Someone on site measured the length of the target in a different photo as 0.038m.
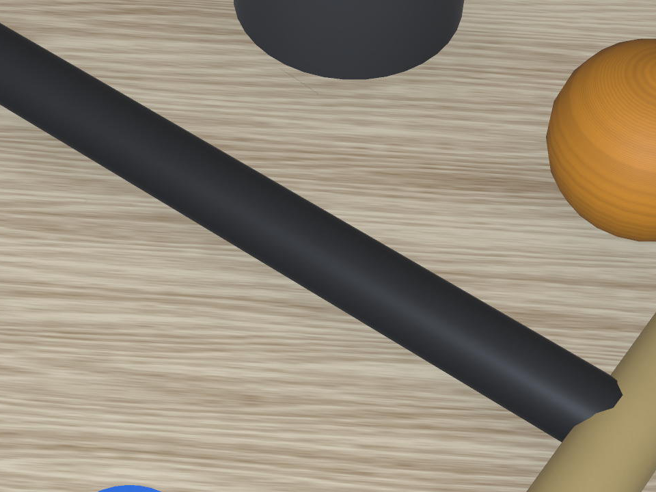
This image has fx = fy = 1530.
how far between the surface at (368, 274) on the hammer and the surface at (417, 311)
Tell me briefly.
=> That's roughly 0.02m.
